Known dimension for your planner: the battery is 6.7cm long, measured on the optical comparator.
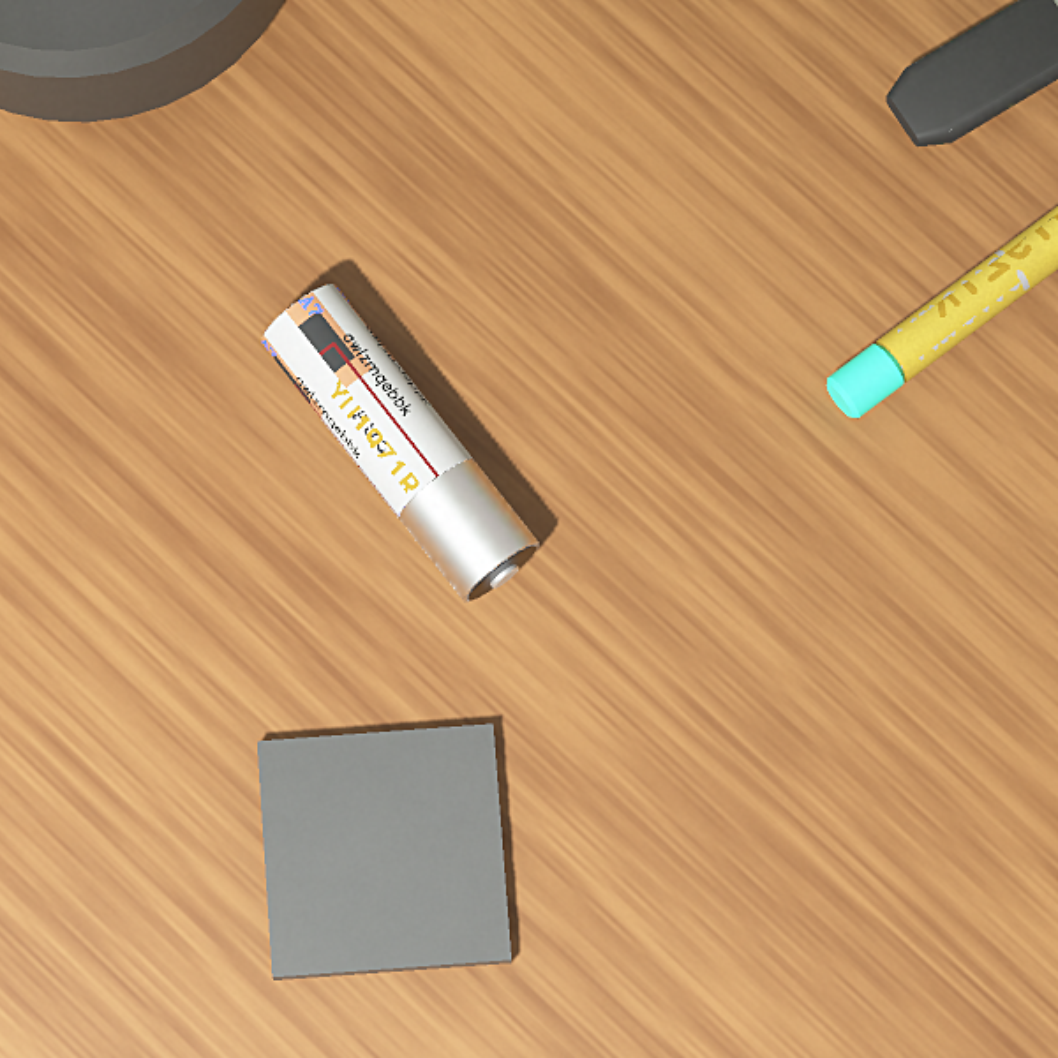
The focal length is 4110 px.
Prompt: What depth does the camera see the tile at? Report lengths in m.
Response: 0.781

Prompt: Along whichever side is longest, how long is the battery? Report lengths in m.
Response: 0.067

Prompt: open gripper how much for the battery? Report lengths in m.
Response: 0.018

